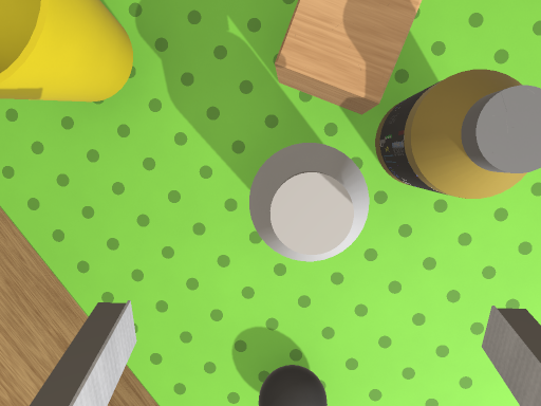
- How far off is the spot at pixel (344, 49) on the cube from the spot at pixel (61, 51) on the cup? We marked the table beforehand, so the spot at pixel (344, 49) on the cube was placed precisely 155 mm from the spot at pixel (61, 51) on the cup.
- 155 mm.
